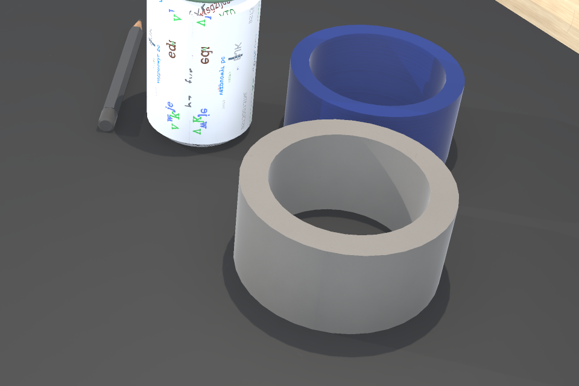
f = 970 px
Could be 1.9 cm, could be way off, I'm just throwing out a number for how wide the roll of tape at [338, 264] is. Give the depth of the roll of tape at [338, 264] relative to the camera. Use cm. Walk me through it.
Actual size ~ 9.8 cm
Endpoints: (236, 218), (450, 234)
Size in pixels = sqrt((450 - 236)**2 + (234 - 218)**2) = 215 px
Depth = focal length * actual size / size in pixels = 970 * 9.8 / 215 = 44.2 cm
